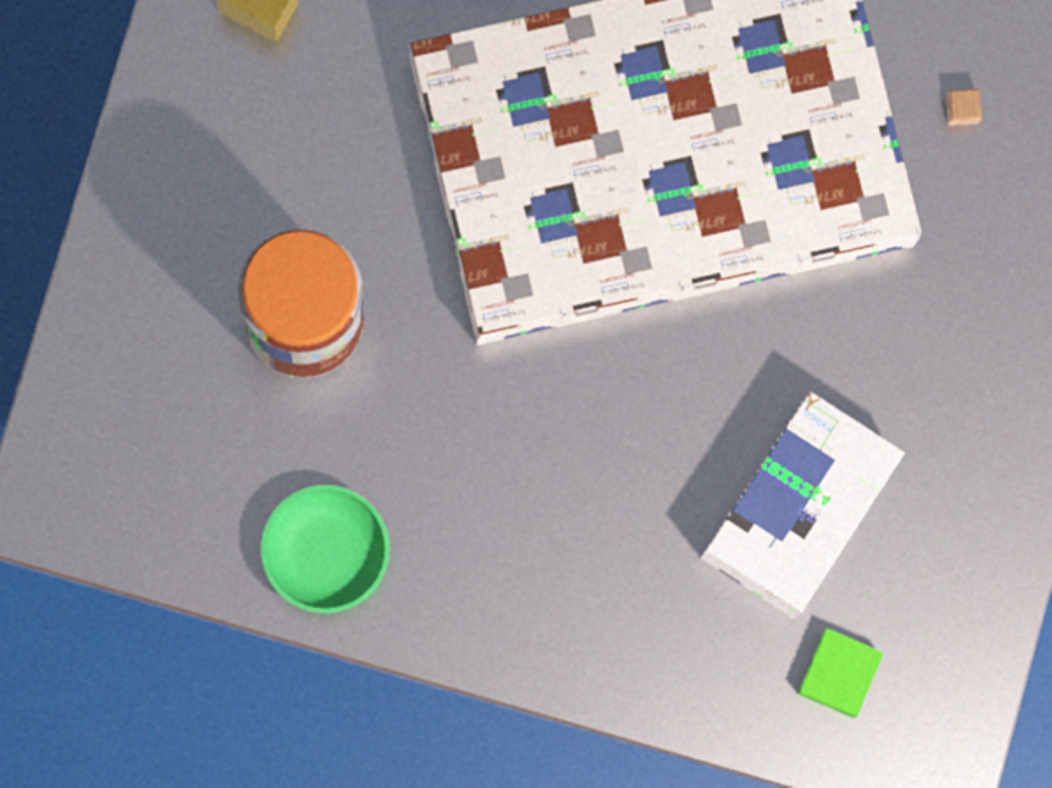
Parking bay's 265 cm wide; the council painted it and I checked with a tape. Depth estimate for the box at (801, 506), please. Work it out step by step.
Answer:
Real size ≈ 13.6 cm
Opposite edges: (748, 589), (856, 423)
Size in the image = √((856 - 748)² + (589 - 423)²) = 198 px
Focal length ≈ 4250 px
Depth = focal length · real size / size in the image = 4250 · 13.6 / 198 = 291.9 cm
